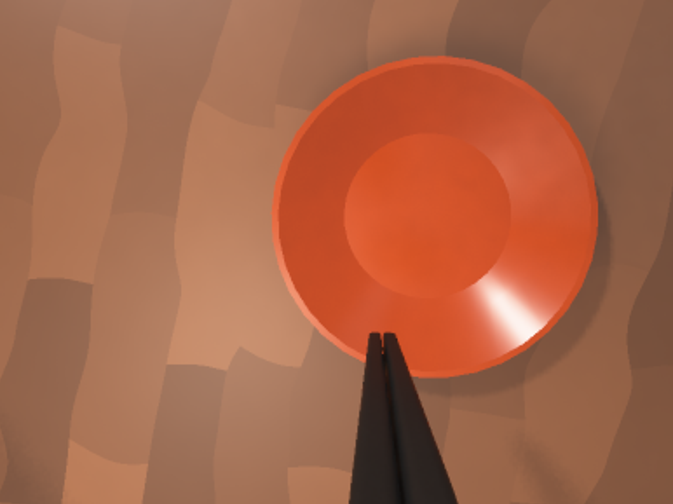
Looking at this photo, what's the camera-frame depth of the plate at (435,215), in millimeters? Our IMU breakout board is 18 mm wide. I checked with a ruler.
227 mm

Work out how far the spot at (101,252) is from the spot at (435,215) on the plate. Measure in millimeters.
168 mm

